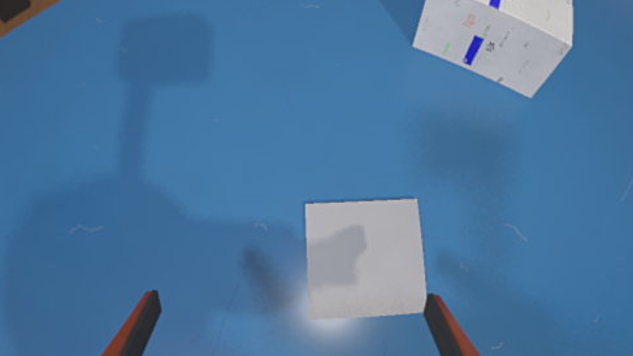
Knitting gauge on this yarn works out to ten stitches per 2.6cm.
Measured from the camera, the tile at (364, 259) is 20cm away.
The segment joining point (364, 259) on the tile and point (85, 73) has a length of 24cm.
